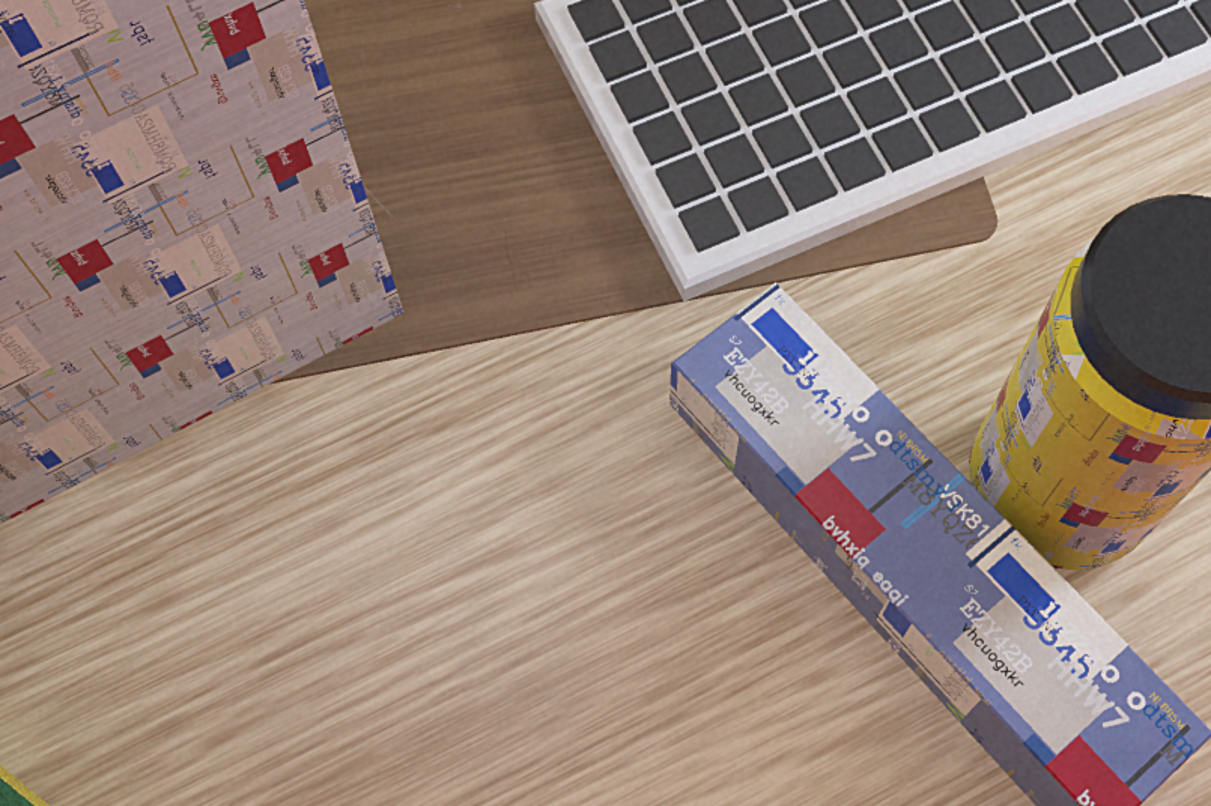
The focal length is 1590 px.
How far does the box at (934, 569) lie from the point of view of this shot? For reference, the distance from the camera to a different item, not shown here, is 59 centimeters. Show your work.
Real span ≈ 5.3 cm
Edges: (867, 620), (989, 504)
Span in pixels = √((989 − 867)² + (620 − 504)²) = 168 px
Depth = focal length × real span / span in pixels = 1590 × 5.3 / 168 = 50.2 cm
